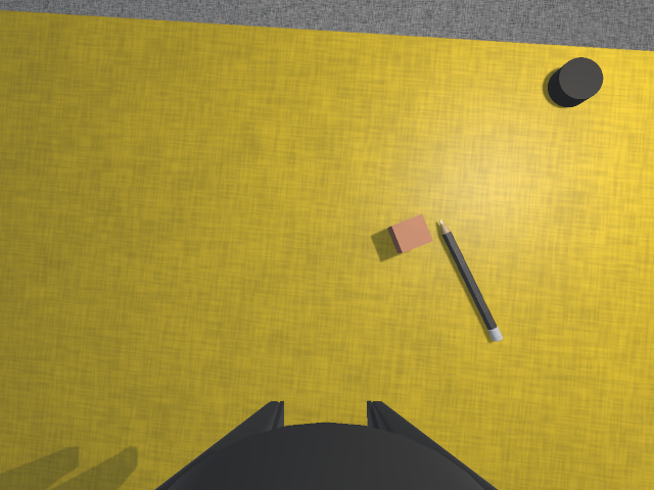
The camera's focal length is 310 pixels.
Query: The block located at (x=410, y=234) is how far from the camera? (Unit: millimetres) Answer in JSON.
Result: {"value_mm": 302}
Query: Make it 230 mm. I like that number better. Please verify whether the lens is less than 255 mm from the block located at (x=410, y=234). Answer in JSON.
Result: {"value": false}
